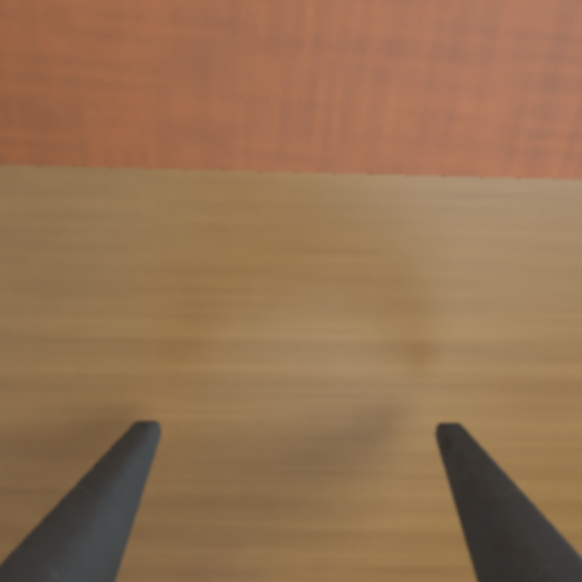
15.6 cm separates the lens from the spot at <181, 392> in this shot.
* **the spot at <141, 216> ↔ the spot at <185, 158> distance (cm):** 2
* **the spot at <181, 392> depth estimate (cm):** 15.6
